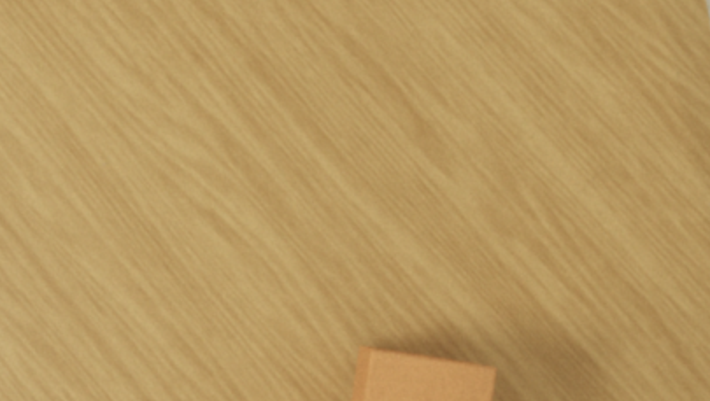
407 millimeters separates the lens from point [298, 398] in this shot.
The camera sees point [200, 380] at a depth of 404 millimeters.
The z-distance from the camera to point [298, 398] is 407 millimeters.
